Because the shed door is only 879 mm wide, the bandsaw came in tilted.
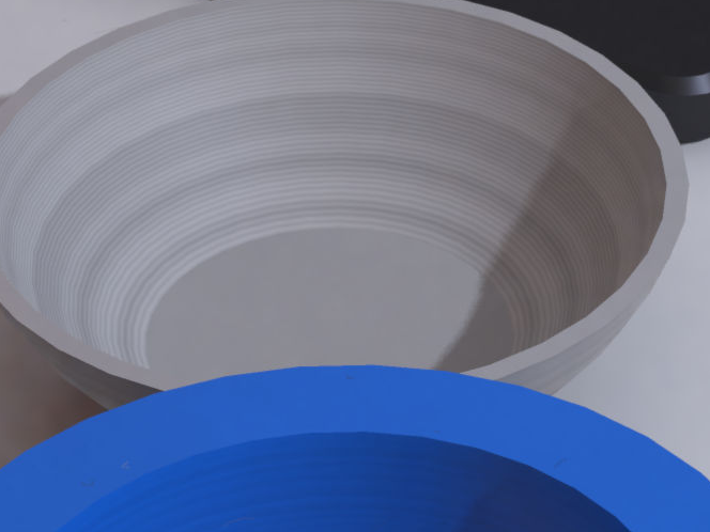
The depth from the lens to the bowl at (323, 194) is 540 mm.
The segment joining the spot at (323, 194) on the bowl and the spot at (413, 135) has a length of 16 mm.
